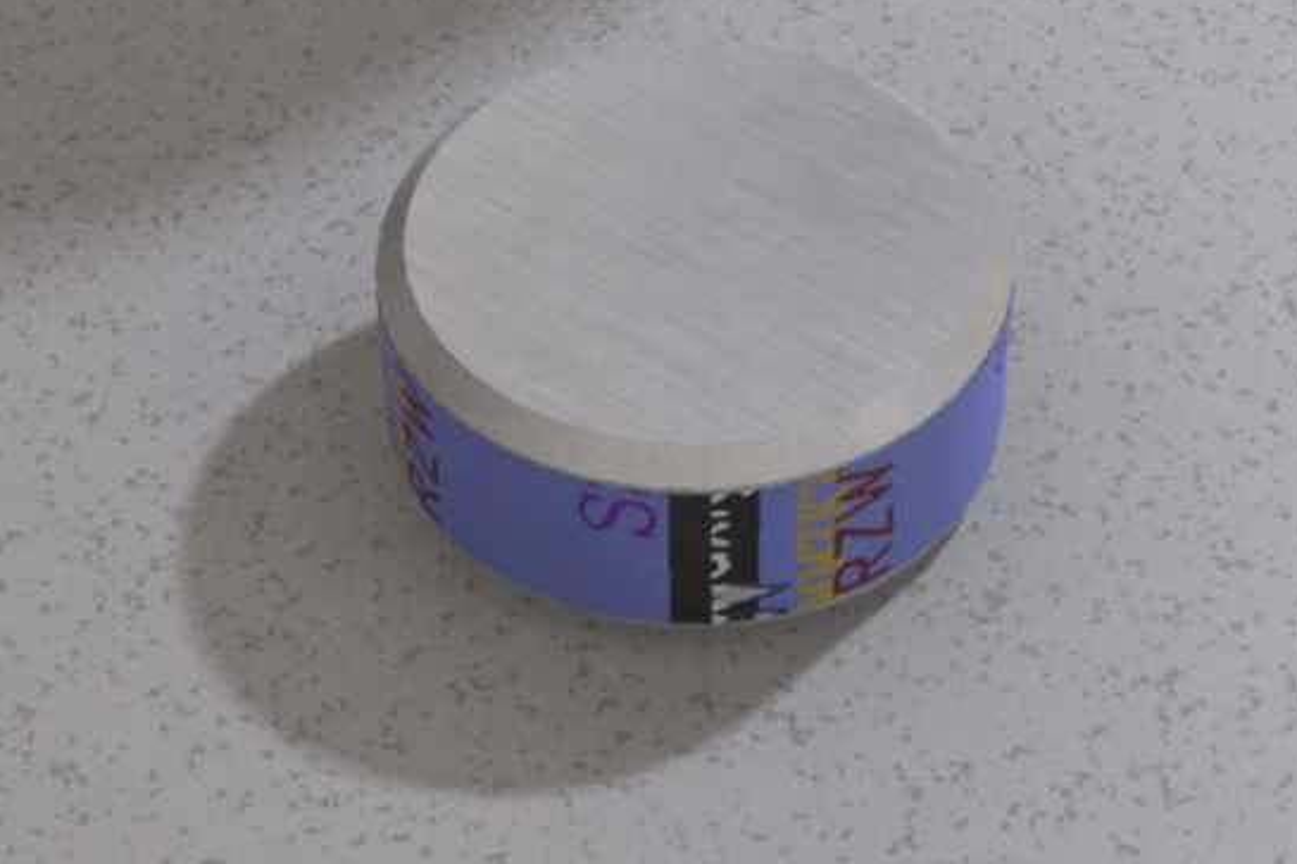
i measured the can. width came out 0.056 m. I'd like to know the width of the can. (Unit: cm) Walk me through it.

Real size = 5.6 cm, as given
Answer: 5.6 cm
